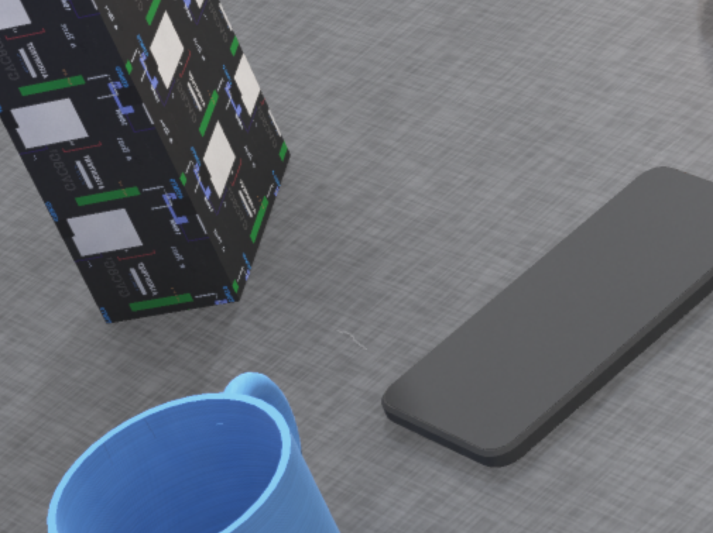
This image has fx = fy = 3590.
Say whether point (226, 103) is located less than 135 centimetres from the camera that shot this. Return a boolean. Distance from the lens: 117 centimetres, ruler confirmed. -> true
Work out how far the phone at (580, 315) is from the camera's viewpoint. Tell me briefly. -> The depth is 107 centimetres.
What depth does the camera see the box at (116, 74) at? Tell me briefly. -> Depth: 111 centimetres.
